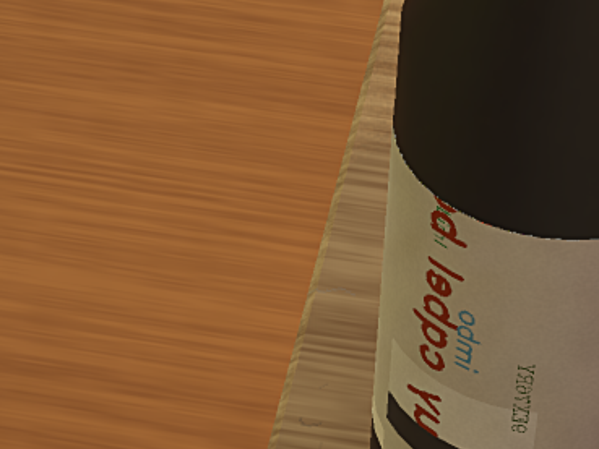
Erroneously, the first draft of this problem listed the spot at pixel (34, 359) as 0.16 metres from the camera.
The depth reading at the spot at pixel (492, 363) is 0.54 metres.
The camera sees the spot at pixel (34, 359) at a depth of 1.64 metres.
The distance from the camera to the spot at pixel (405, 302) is 0.55 metres.
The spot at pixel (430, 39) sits 0.51 metres from the camera.
